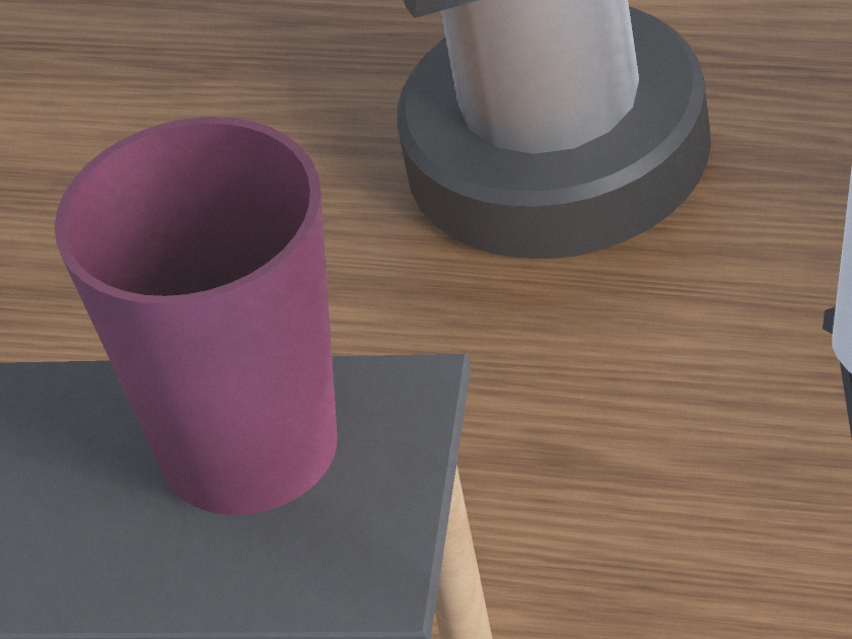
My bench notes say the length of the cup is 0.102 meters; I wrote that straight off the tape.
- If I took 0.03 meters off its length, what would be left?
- 0.072 meters
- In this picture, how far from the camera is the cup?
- 0.959 meters
